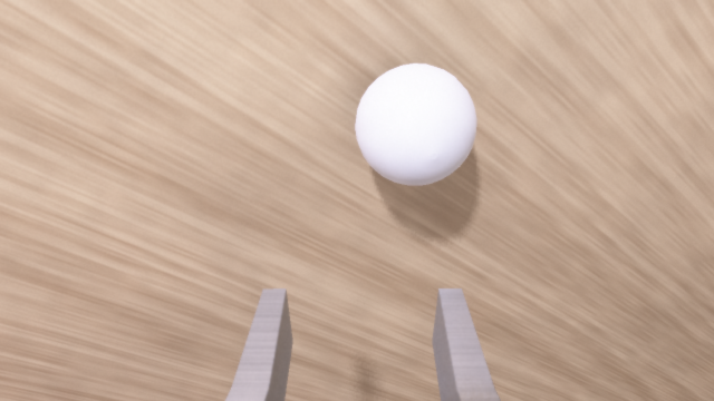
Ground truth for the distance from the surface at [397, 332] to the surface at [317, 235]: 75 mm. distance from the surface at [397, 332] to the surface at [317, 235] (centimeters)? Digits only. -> 7.5
